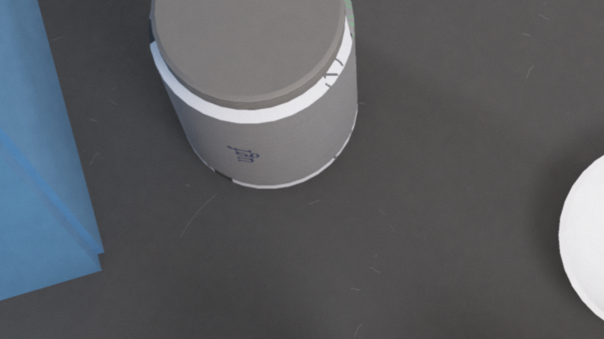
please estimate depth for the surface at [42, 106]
66.3 centimetres
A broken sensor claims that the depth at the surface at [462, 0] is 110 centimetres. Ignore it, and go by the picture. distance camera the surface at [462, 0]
75.9 centimetres
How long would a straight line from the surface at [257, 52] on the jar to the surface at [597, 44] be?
21.5 centimetres
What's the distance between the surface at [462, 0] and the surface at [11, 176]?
28.8 centimetres
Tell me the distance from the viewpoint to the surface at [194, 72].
61.4 centimetres
